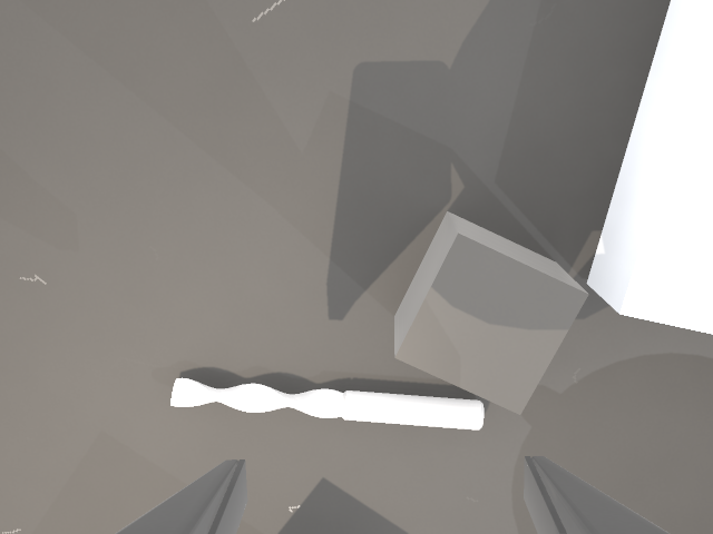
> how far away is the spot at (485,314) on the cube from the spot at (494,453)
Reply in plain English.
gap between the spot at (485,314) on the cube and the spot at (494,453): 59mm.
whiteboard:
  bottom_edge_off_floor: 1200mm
In the real scene, the spot at (485,314) on the cube and the spot at (494,453) are separated by 59mm, point to point.
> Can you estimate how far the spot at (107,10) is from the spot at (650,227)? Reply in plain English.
In the real scene, the spot at (650,227) and the spot at (107,10) are separated by 137mm, point to point.
